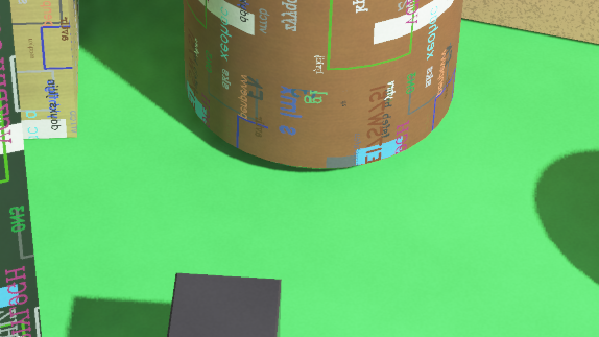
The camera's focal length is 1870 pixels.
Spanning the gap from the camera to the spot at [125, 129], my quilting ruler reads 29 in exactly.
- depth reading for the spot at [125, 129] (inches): 29
